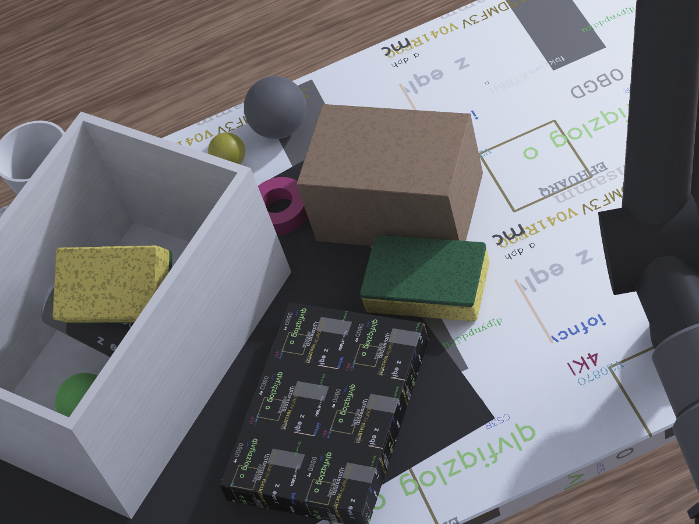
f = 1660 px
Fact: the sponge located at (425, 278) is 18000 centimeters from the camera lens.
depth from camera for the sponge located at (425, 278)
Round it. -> Roughly 159 centimeters. The 18000 centimeters figure must have the wrong number or unit.
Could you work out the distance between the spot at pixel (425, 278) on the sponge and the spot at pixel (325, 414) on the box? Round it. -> 17 centimeters
